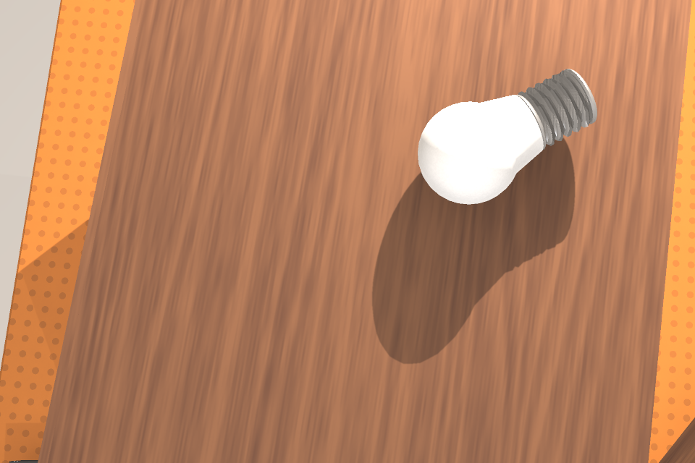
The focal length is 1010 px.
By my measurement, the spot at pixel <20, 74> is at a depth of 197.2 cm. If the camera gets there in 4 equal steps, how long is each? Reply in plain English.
It works out to 49.3 cm.

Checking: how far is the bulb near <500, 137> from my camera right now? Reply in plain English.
That's 52.1 cm.

